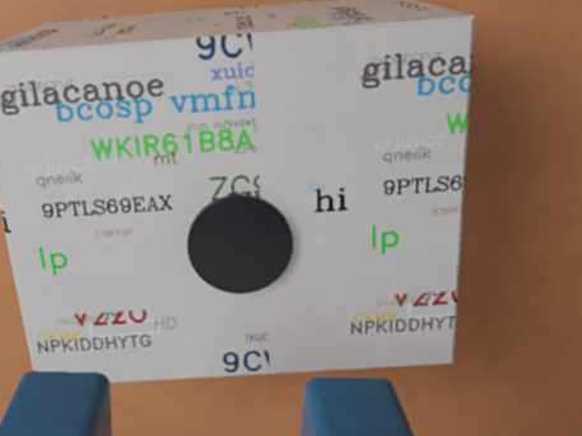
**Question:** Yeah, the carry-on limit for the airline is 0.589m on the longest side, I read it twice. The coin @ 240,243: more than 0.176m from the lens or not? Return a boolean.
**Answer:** false

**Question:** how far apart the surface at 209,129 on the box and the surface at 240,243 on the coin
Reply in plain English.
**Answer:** About 0.025m, straight-line.

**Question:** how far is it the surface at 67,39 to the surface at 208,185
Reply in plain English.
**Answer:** About 0.044m, straight-line.

